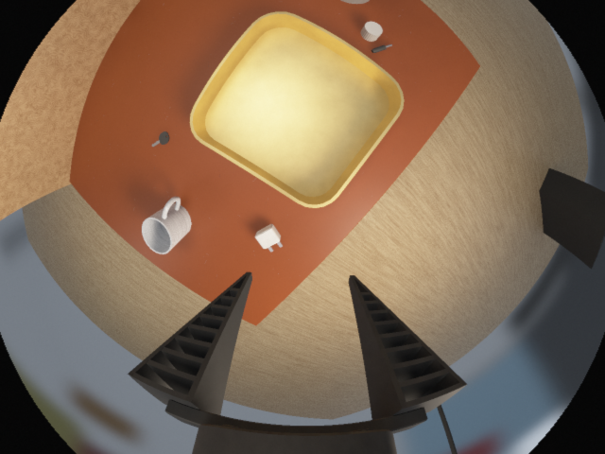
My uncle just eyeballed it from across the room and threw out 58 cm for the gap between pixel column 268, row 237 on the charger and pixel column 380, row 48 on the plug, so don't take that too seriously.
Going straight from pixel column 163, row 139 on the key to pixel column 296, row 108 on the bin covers 27 cm.
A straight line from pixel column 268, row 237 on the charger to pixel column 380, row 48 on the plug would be 42 cm long.
